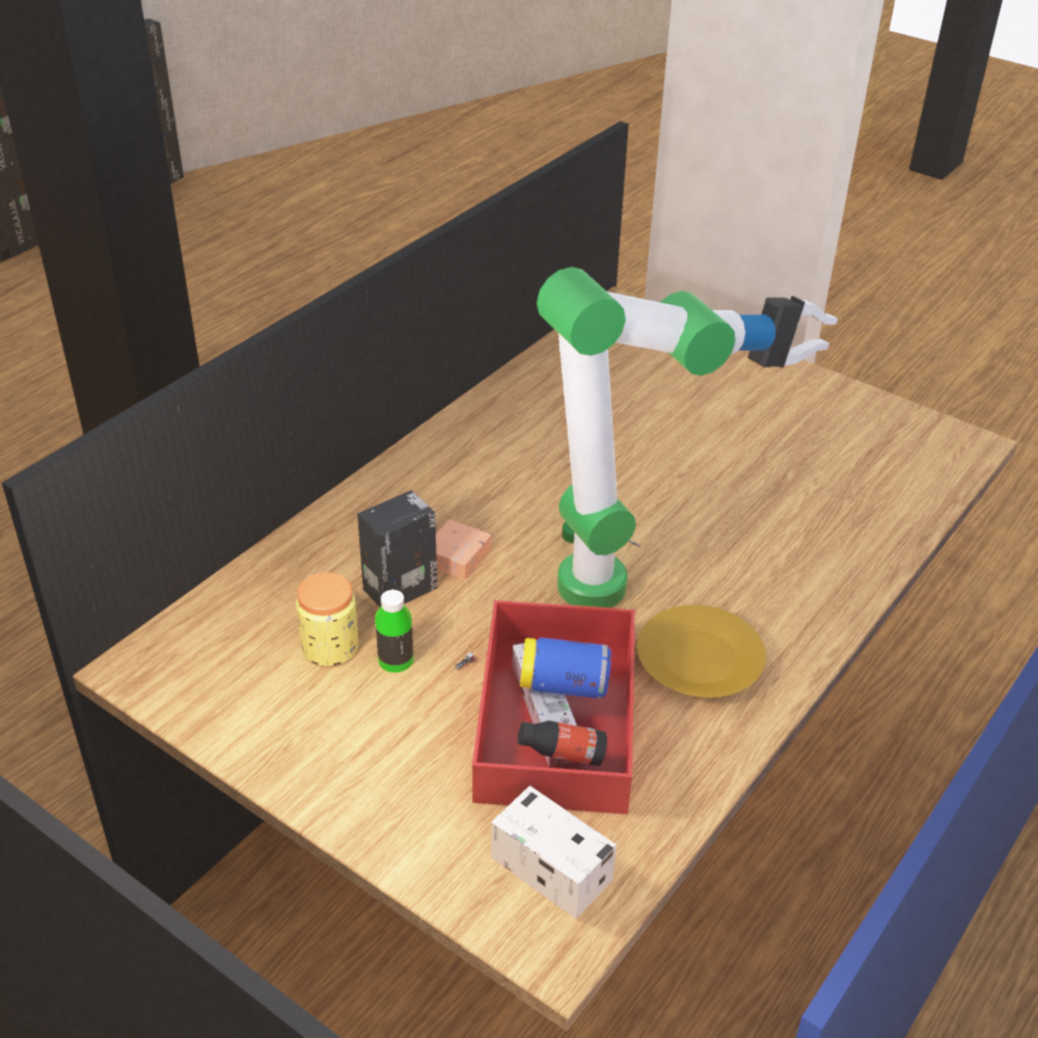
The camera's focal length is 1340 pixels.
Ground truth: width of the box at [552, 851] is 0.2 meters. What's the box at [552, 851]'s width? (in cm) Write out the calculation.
Physical size = 20.0 cm, as given
There's nothing to calculate: the width is 20.0 cm.
